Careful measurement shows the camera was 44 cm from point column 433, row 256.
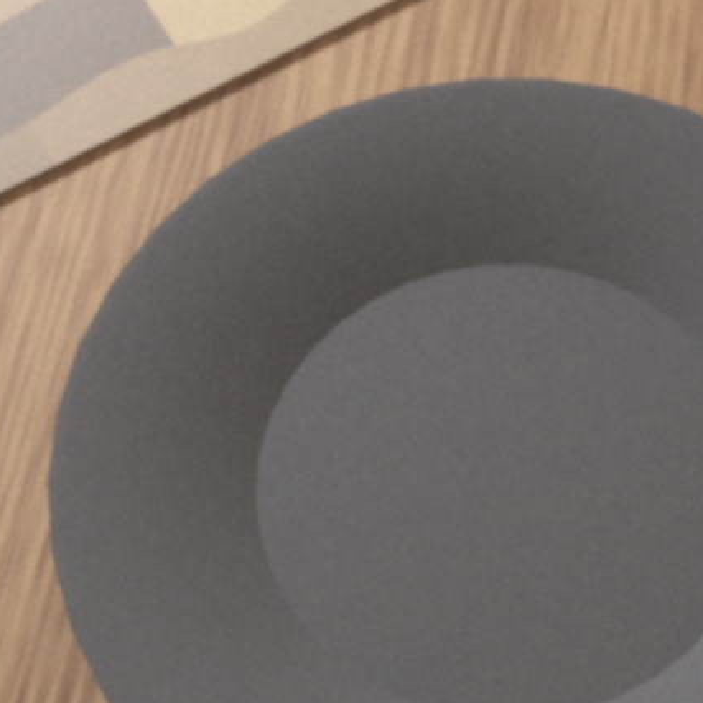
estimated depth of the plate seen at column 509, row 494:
41.2 cm
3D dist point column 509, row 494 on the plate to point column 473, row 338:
3.9 cm
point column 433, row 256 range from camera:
44 cm
